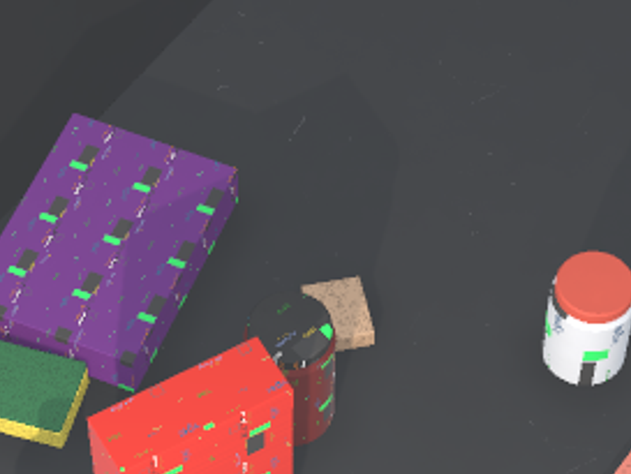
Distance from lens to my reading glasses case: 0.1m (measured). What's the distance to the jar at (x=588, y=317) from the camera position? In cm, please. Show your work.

Real size ≈ 7.0 cm
Endpoints: (549, 311), (629, 324)
Size in the image = √((629 - 549)² + (324 - 311)²) = 81 px
Focal length ≈ 2460 px
Distance = focal length · real size / size in the image = 2460 · 7.0 / 81 = 212.6 cm
